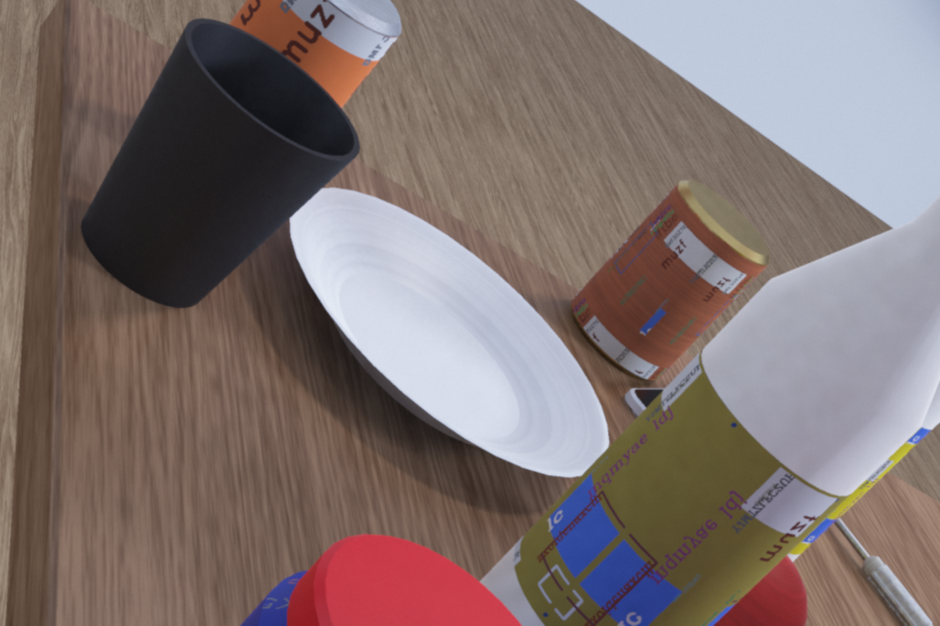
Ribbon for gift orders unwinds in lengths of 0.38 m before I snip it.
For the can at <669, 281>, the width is 0.07 m.
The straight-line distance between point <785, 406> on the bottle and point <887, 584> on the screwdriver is 0.47 m.
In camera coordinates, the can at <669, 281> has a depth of 0.95 m.
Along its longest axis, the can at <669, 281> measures 0.12 m.
